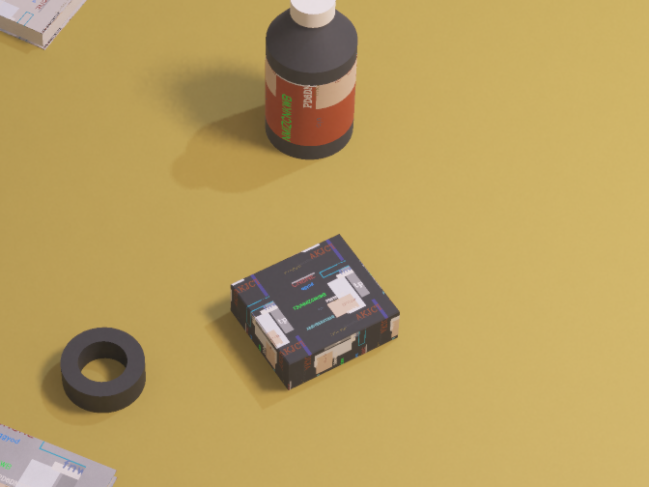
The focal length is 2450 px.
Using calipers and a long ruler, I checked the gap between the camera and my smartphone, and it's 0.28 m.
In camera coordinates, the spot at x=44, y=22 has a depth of 1.8 m.
